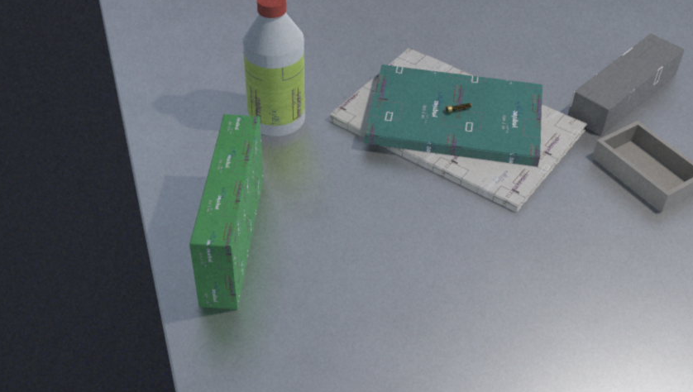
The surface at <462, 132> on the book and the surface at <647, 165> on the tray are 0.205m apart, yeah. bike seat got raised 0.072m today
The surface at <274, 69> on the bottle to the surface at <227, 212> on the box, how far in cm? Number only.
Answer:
20.8
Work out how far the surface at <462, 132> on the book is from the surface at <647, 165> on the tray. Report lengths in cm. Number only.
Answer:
20.5
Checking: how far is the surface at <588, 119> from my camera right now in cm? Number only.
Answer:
101
